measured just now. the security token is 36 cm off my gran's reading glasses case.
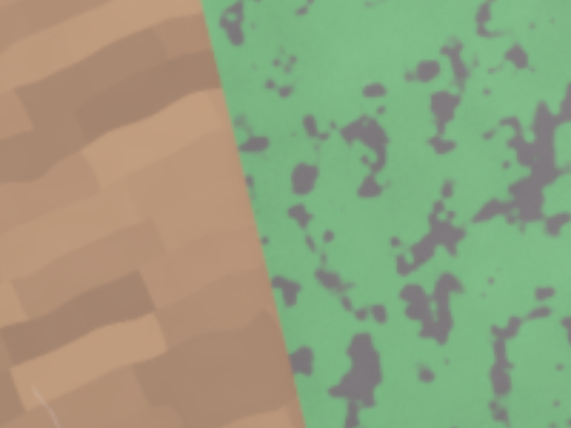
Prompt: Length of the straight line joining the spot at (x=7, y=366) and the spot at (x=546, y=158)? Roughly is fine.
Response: 11 cm.

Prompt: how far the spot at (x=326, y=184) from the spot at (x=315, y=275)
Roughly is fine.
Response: 2 cm.

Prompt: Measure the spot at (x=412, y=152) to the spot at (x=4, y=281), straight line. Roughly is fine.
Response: 8 cm.

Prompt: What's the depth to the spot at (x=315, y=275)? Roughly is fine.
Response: 25 cm.

